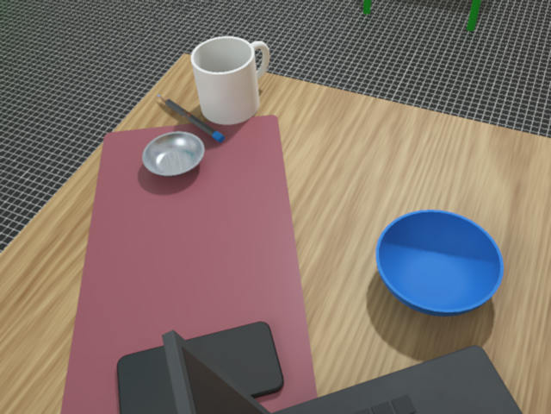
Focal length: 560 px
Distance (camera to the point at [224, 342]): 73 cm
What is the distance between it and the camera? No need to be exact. 73 cm
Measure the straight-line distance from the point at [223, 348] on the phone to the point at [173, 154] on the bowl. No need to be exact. 38 cm
